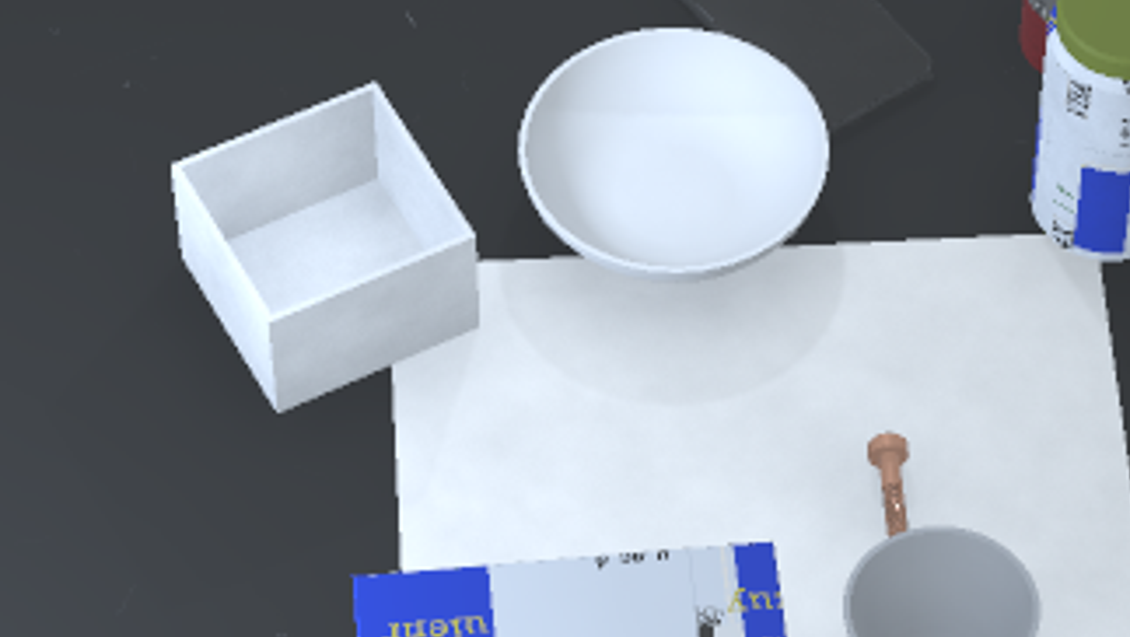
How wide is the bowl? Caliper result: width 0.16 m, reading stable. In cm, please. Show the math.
Actual size ≈ 16.0 cm, as given
No estimate is needed, so the answer is 16.0 cm.
